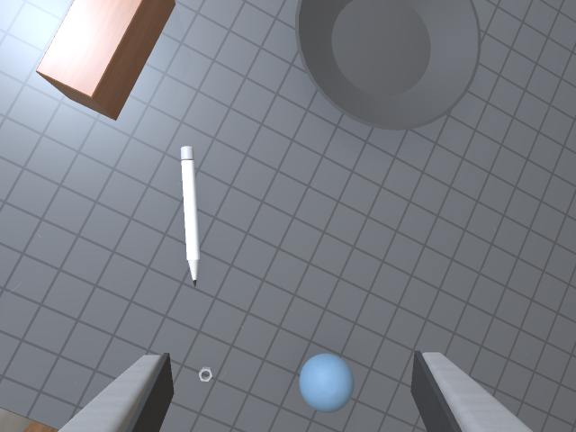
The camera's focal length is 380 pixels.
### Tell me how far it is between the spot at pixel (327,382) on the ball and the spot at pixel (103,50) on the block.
About 28.1 centimeters apart.

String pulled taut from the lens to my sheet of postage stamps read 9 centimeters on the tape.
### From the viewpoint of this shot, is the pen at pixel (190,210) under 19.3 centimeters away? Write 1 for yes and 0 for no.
0

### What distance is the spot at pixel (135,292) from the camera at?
Estimated at 30.5 centimeters.

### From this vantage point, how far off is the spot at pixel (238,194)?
Depth: 32 centimeters.

